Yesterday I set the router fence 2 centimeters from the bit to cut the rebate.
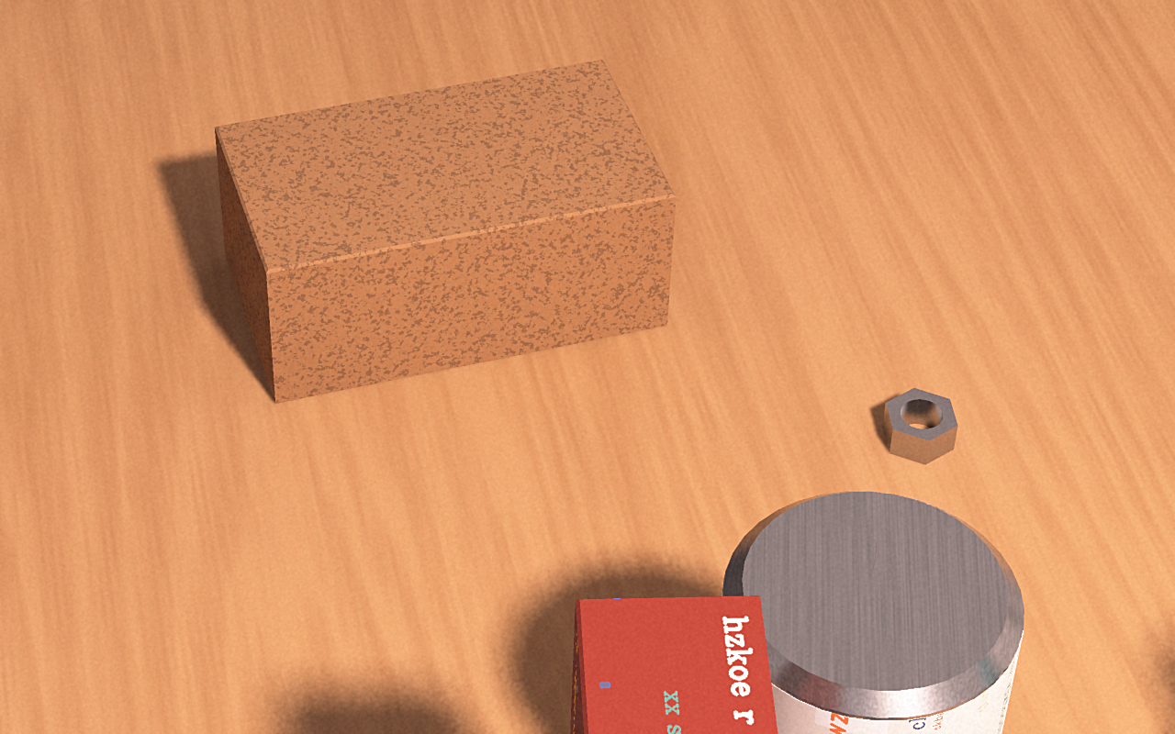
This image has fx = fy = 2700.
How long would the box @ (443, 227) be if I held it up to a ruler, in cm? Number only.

13.7

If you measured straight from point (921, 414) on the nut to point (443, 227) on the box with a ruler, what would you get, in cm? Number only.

15.1

